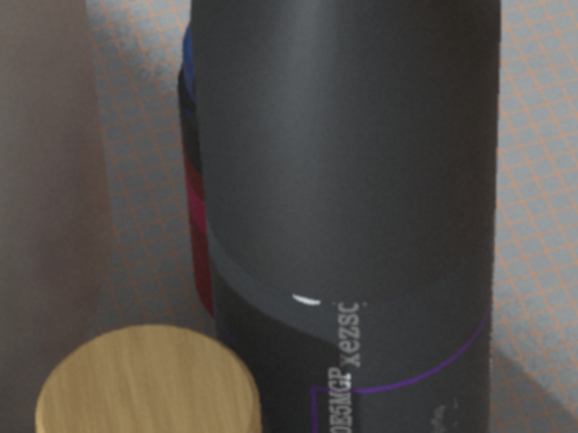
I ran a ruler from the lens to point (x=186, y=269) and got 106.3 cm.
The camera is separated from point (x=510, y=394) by 102 cm.
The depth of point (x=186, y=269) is 106.3 cm.
